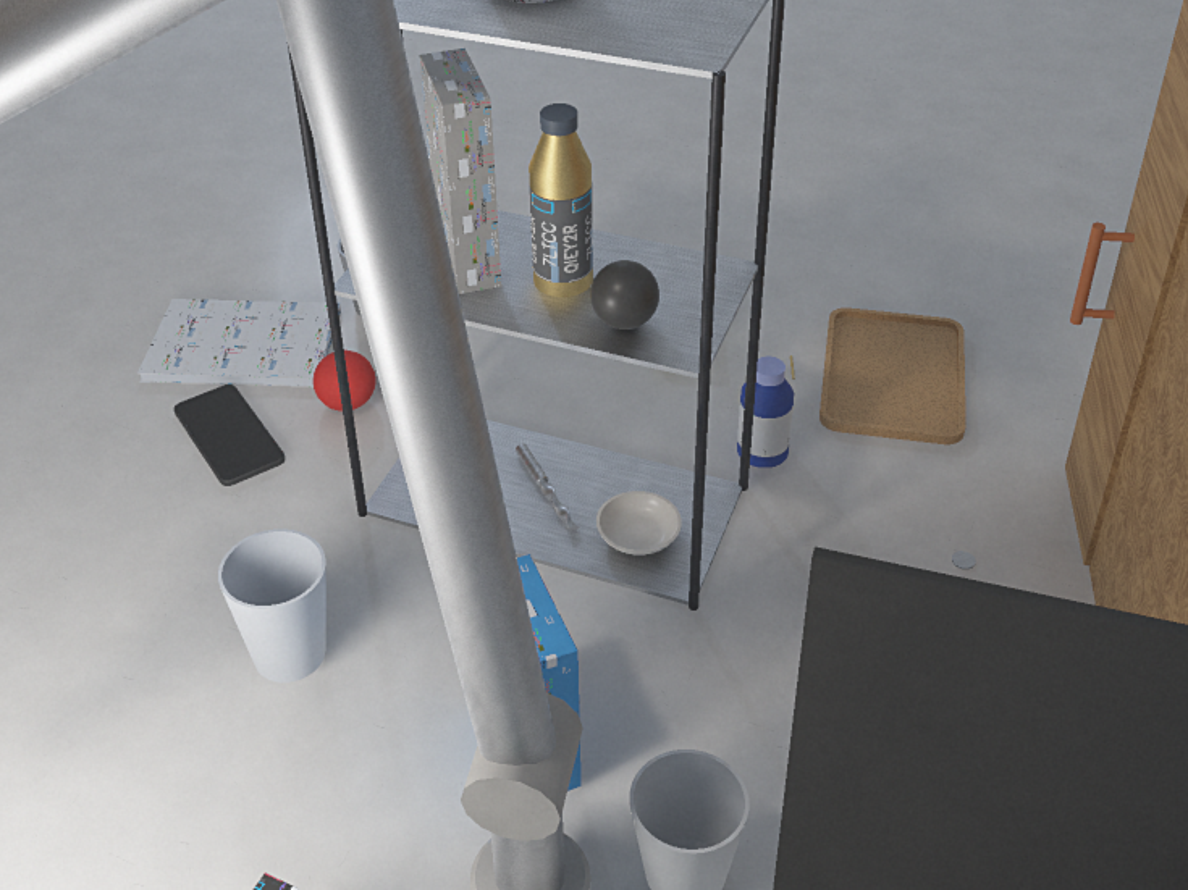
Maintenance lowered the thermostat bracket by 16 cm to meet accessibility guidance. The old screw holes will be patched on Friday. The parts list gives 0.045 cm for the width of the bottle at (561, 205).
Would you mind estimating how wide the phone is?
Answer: Maybe 6.9 cm.
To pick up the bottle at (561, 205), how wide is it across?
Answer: About 4.9 cm, going by the photo. Is 0.045 cm a typo?
